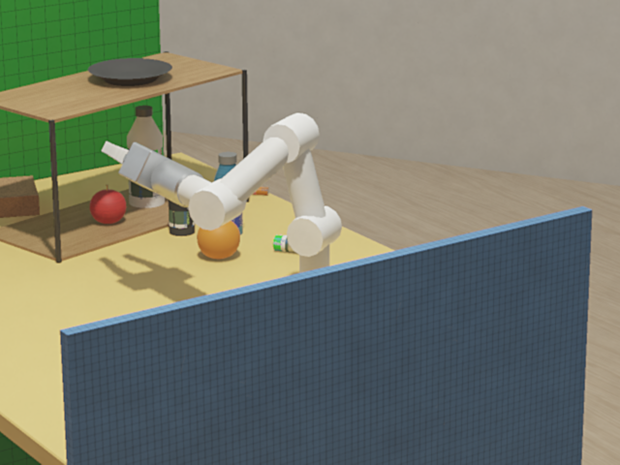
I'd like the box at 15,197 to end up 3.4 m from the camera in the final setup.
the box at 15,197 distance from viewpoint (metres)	3.3
